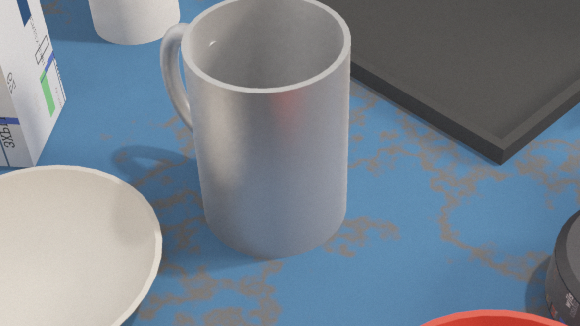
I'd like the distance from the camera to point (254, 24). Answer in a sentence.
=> The camera is separated from point (254, 24) by 0.419 m.
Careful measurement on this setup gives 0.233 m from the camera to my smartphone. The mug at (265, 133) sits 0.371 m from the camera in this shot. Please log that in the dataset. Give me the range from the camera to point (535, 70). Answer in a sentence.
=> The depth of point (535, 70) is 0.53 m.
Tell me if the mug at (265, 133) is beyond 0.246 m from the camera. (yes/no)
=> Yes.
